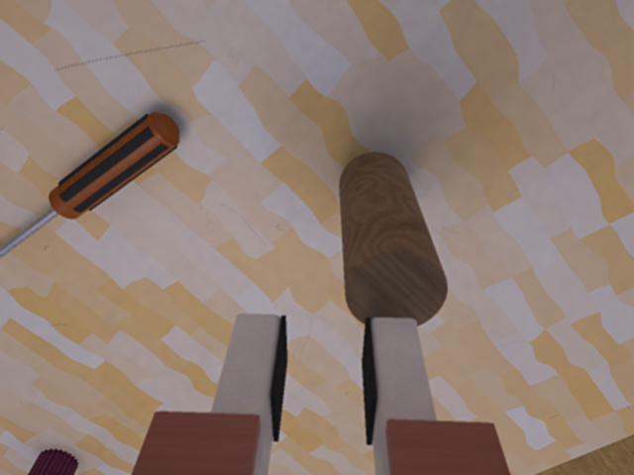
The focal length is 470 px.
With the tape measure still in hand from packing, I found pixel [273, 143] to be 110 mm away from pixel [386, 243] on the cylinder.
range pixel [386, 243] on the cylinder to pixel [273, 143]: 110 mm
